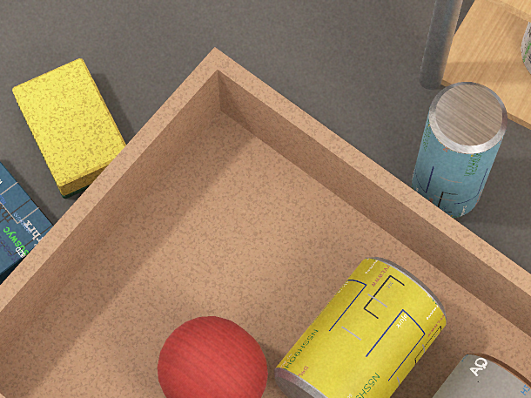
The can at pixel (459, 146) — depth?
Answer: approx. 94.3cm
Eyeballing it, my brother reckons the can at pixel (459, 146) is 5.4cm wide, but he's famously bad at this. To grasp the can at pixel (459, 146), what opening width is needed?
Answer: approx. 5.1cm
